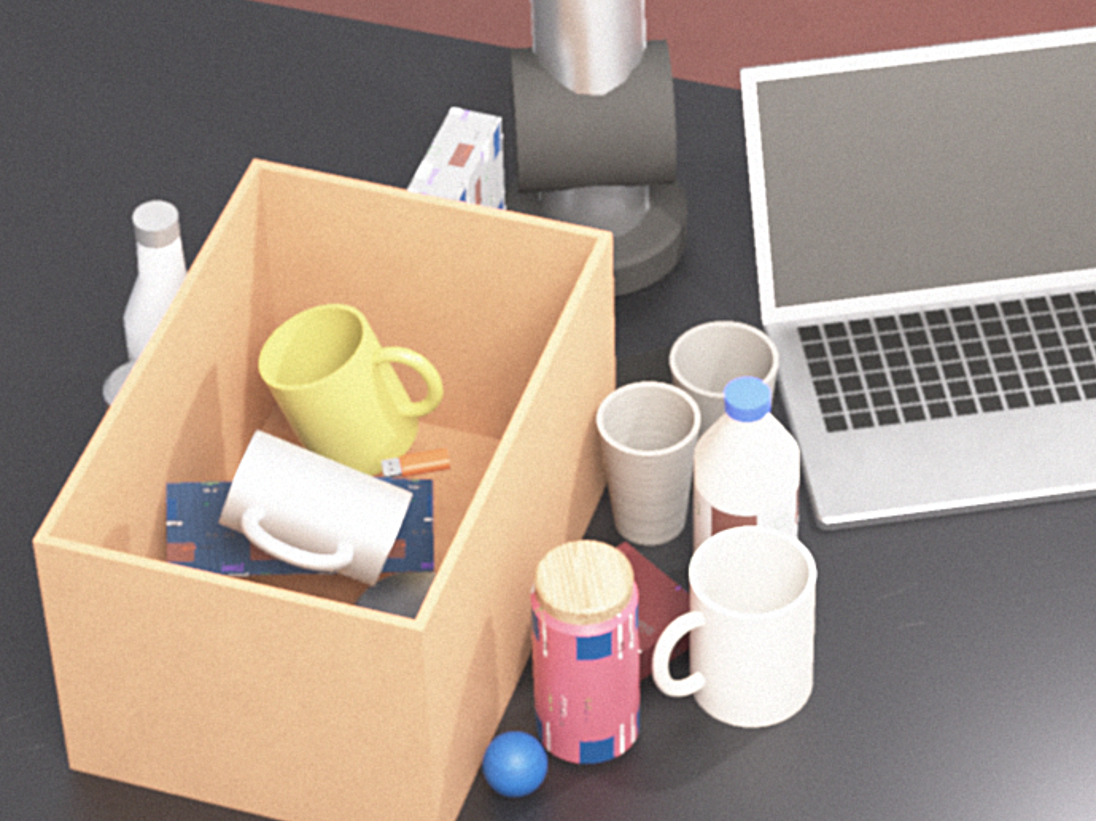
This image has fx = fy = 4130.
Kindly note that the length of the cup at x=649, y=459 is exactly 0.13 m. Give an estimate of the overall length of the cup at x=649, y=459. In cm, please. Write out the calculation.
True size = 13.0 cm (your figure)
No estimate is needed, so the answer is 13.0 cm.
